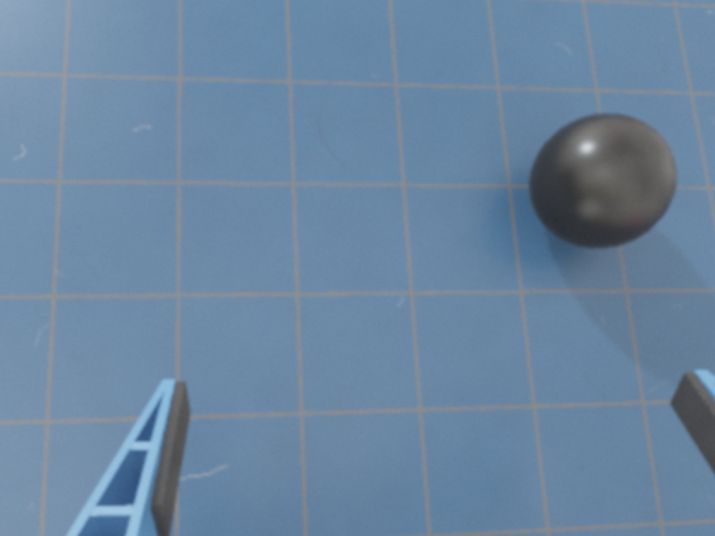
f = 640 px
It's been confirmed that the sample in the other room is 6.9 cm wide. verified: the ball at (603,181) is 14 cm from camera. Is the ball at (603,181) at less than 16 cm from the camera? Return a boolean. True
